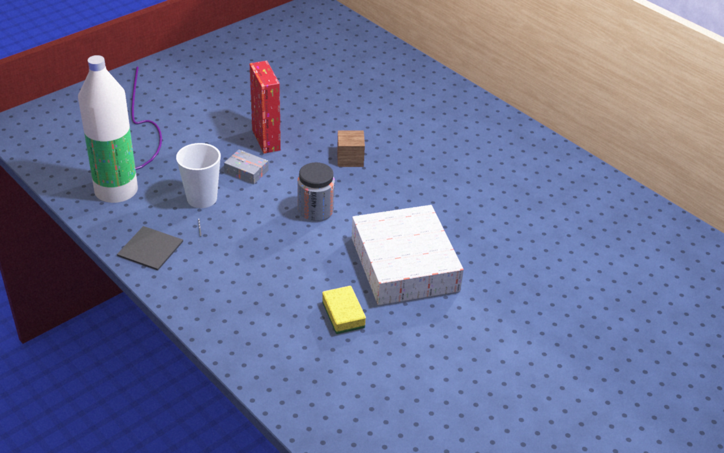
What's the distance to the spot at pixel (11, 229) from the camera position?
Around 2.46 meters.

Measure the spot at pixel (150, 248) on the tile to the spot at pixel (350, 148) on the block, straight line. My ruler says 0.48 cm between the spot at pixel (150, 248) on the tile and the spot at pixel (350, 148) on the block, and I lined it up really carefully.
That 0.48 cm doesn't fit this picture. I'd estimate 0.48 meters.

